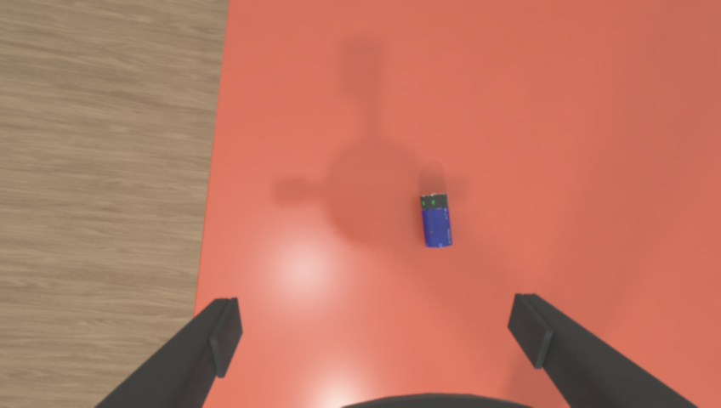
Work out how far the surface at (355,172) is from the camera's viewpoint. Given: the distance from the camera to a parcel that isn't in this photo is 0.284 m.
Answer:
Maybe 0.301 m.
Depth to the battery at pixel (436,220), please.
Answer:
Close to 0.285 m.
